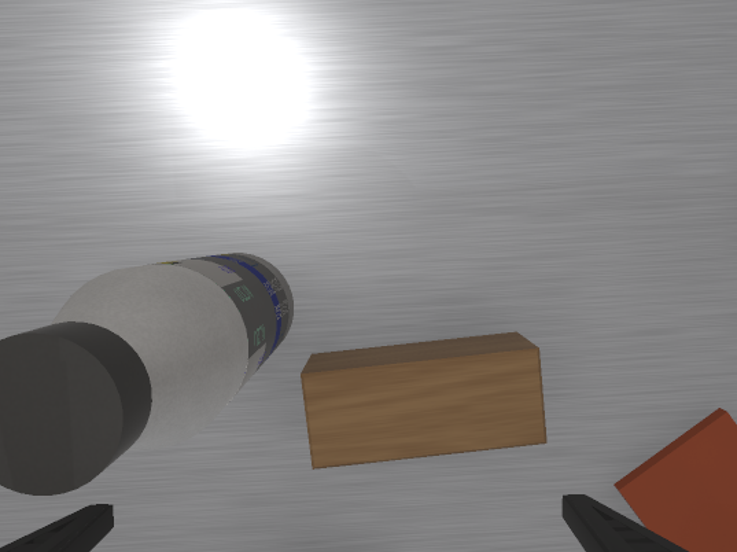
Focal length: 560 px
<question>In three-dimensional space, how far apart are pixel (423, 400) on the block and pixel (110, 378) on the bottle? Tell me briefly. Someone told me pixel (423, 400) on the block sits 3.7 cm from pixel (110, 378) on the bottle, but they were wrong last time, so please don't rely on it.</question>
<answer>approx 13.1 cm</answer>
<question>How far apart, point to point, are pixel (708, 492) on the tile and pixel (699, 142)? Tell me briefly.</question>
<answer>About 15.5 cm apart.</answer>
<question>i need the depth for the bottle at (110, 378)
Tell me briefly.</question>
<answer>Roughly 10.1 cm.</answer>
